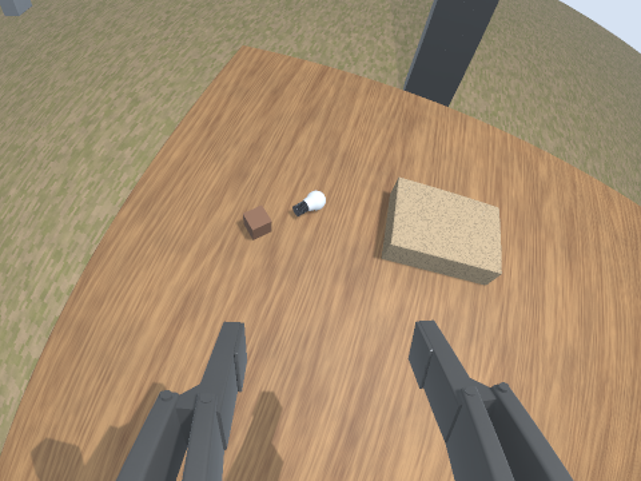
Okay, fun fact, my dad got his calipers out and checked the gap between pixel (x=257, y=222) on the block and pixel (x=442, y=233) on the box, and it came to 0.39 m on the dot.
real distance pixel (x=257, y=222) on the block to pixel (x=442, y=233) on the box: 0.39 m
